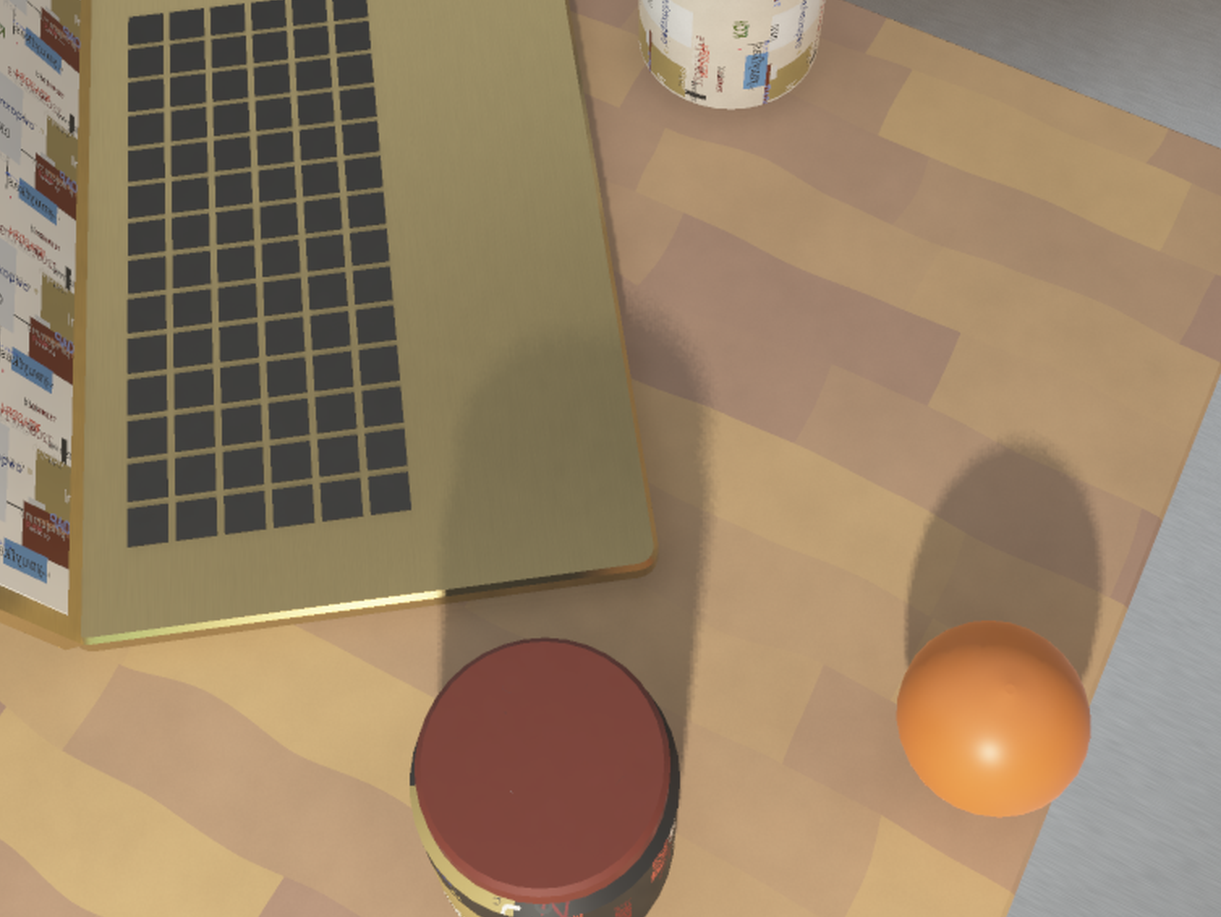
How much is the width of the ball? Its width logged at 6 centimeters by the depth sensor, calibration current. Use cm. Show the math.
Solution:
Real size: about 6.0 cm (given)
There's nothing to calculate: the width is 6.0 cm.
